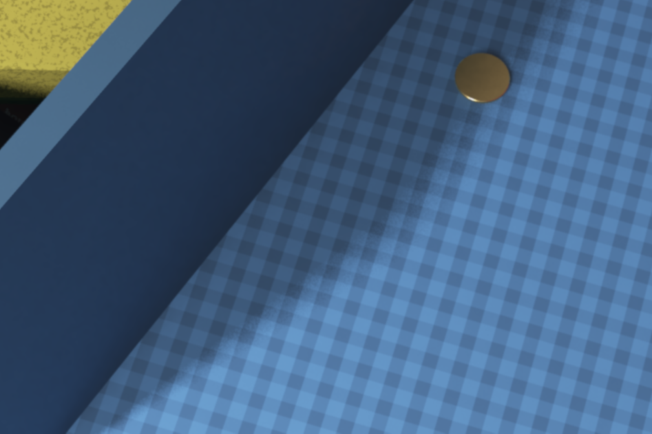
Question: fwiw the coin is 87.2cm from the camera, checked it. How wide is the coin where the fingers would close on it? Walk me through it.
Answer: Depth ≈ 87.2 cm (given)
Edges: (454, 78), (509, 78)
Span in the image = 509 - 454 = 55 px
Focal length ≈ 1940 px
Real span = depth * span in the image / focal length = 87.2 * 55 / 1940 = 2.5 cm
